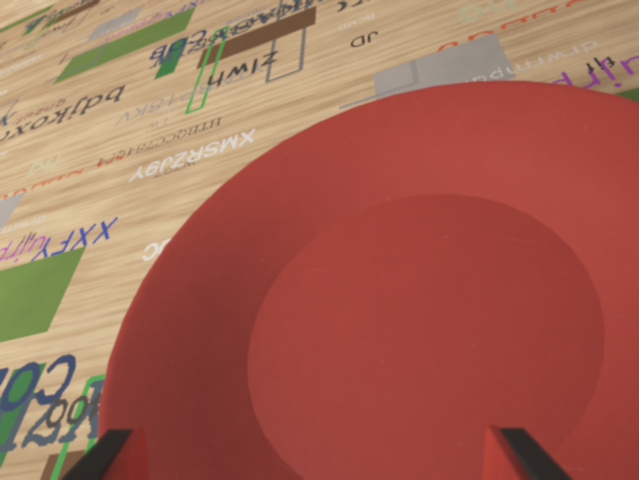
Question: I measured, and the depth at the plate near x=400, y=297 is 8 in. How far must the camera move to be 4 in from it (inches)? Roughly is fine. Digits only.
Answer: 4

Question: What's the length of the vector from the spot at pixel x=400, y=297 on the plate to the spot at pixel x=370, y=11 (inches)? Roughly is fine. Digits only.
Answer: 11

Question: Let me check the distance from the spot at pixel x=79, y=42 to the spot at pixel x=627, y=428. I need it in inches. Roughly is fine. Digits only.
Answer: 30

